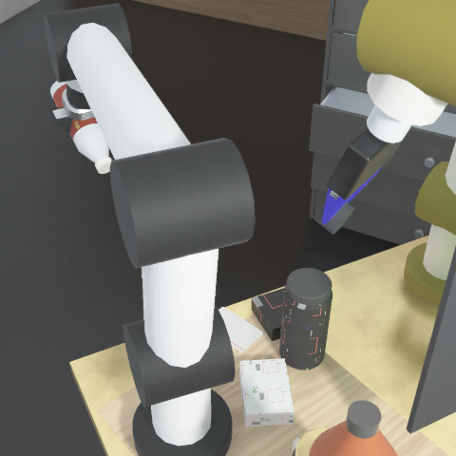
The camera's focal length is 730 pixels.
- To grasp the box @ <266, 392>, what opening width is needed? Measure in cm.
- 6.8 centimetres
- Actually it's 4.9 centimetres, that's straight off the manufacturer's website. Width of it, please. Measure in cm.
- 4.9 centimetres
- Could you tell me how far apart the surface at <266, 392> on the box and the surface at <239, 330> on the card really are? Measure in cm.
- 10.8 centimetres
